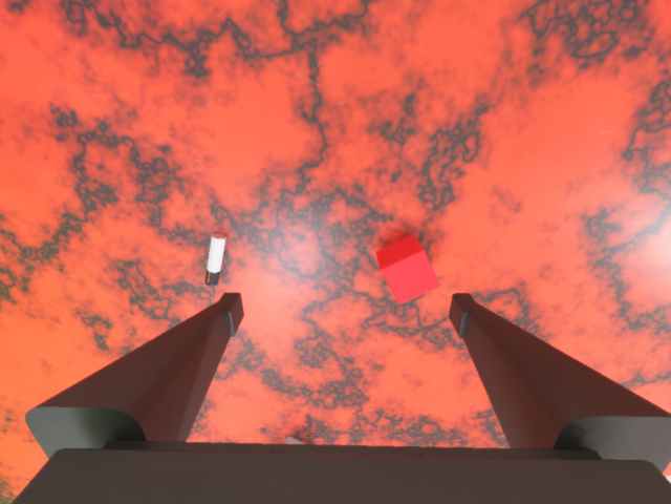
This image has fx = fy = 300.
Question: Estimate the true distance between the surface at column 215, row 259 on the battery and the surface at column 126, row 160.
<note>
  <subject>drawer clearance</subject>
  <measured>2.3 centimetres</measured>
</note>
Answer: ~9.7 centimetres

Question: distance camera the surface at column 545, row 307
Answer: ~26.2 centimetres

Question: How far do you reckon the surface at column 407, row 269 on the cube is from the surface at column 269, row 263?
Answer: ~11.3 centimetres

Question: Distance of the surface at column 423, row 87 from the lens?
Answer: ~20.2 centimetres

